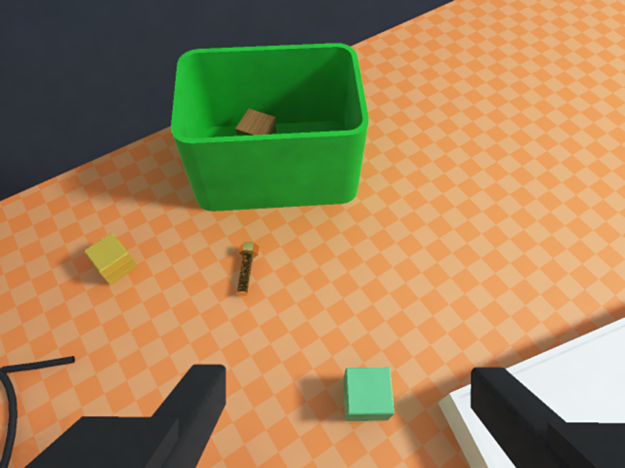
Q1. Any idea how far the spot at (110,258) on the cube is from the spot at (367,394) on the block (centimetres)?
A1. about 20 cm

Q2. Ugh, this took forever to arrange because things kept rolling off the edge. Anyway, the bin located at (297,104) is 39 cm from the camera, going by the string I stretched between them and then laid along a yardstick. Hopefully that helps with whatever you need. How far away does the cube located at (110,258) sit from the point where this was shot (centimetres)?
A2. about 32 cm

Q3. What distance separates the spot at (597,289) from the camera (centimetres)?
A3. about 33 cm

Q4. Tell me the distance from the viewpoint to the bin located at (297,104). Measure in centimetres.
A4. 39 cm

